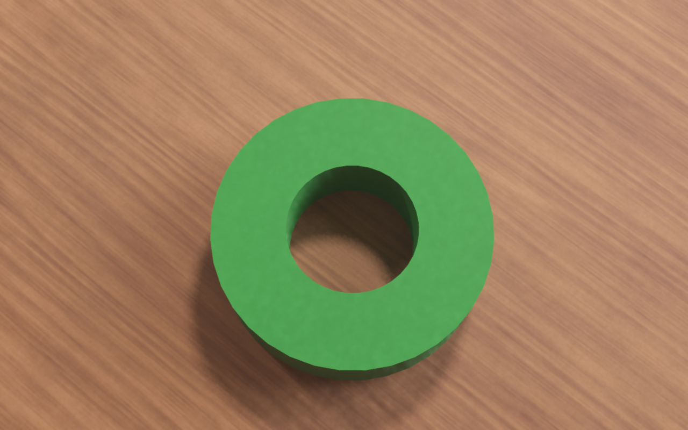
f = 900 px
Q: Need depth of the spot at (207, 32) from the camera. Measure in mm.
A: 252 mm
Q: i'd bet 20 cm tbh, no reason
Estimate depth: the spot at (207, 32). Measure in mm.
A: 252 mm
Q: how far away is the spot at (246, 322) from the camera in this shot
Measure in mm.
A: 209 mm
